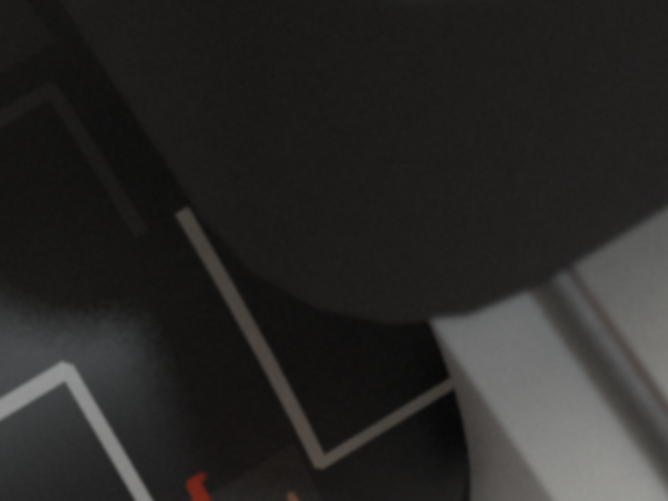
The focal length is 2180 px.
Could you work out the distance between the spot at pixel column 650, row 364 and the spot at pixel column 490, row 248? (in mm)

15 mm

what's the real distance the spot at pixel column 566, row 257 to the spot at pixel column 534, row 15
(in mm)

36 mm

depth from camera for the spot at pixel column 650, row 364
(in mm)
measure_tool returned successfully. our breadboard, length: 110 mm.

125 mm

